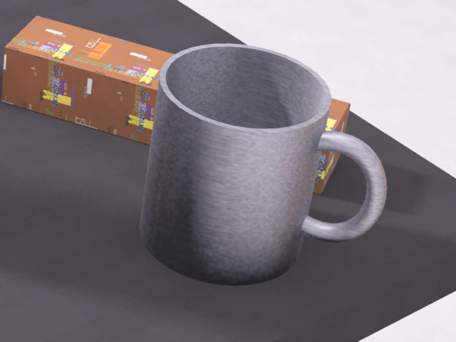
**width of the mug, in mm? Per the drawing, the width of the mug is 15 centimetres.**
150 mm.

